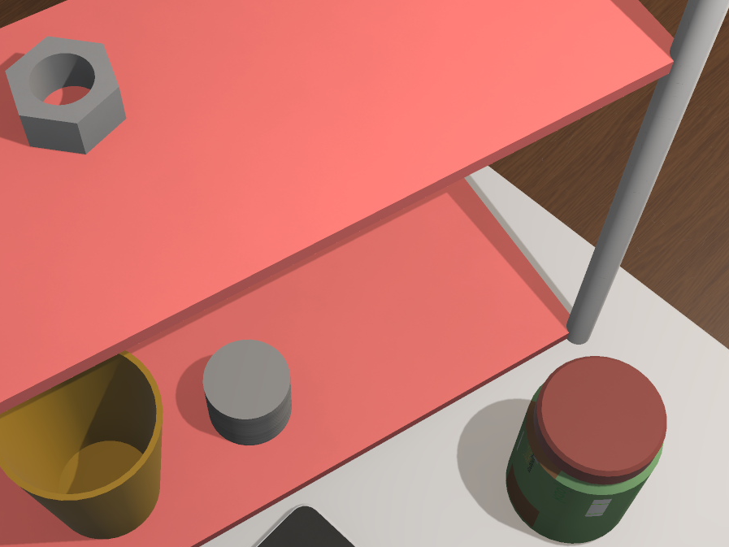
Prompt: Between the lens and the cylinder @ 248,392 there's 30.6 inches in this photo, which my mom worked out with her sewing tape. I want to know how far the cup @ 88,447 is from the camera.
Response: 31.4 inches

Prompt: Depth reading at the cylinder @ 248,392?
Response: 30.6 inches

